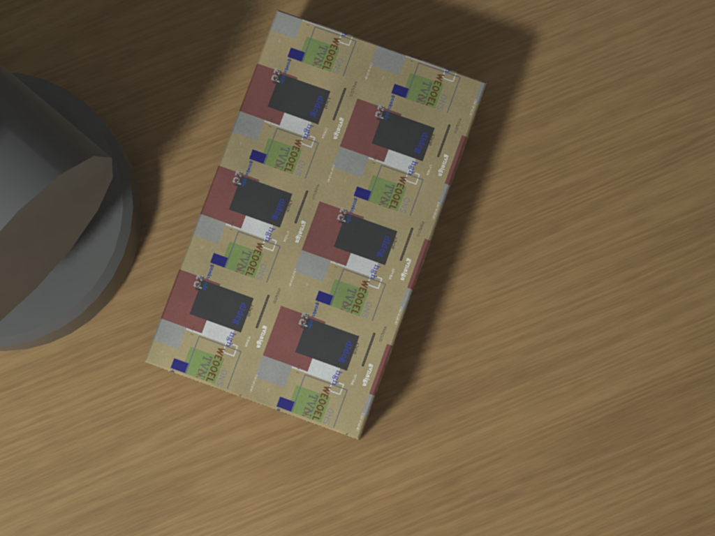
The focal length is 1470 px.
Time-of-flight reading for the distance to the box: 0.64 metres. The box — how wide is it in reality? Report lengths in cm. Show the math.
Distance ≈ 64.0 cm (given)
Opposite edges: (211, 184), (423, 261)
Apparent span = √((423 − 211)² + (261 − 184)²) = 226 px
True span = distance × apparent span / focal length = 64.0 × 226 / 1470 = 9.8 cm
